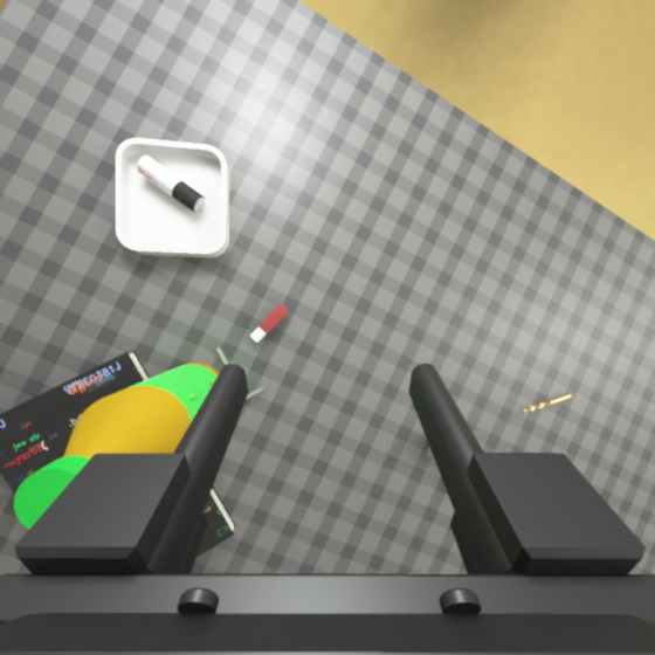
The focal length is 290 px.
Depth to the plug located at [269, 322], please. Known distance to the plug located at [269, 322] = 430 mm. 430 mm.
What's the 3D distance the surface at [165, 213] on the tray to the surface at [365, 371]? 386 mm.
